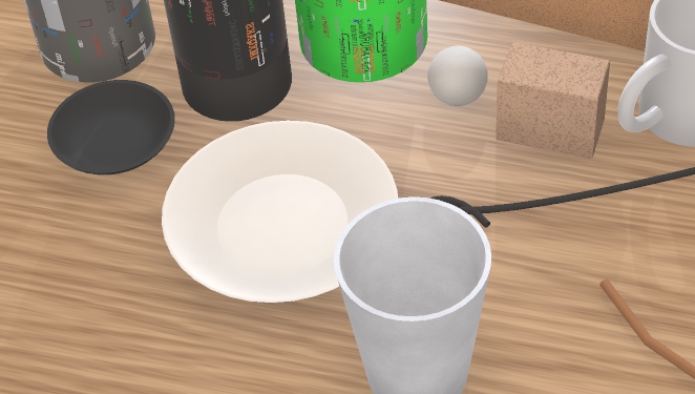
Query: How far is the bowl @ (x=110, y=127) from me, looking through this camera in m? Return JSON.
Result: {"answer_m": 1.014}
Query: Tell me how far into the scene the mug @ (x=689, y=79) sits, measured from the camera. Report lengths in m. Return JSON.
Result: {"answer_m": 0.934}
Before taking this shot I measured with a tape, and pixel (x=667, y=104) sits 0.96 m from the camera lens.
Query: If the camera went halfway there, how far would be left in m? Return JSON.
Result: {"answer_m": 0.48}
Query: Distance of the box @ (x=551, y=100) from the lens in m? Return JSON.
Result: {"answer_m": 0.947}
